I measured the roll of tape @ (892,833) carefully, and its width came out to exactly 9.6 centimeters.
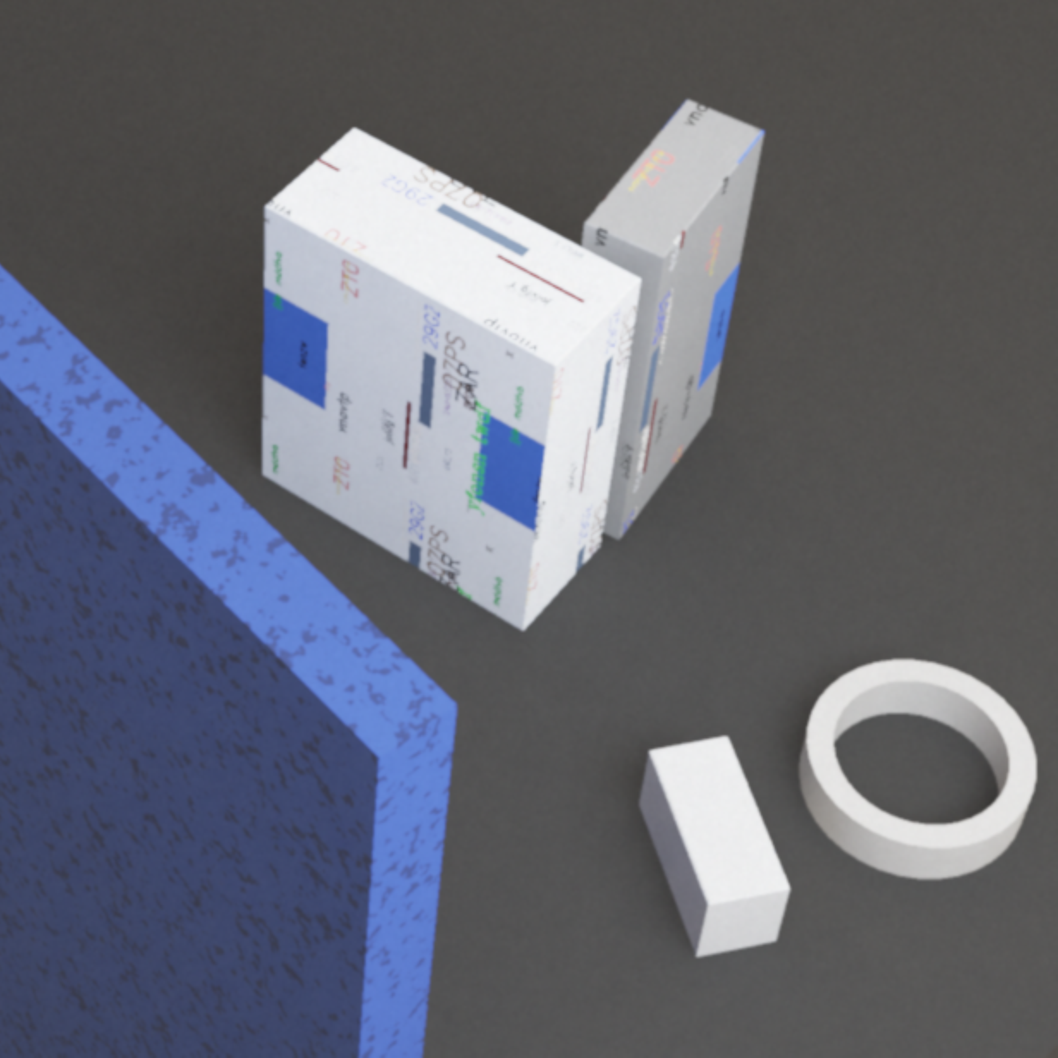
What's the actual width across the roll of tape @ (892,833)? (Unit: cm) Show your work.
True size = 9.6 cm (your figure)
Answer: 9.6 cm
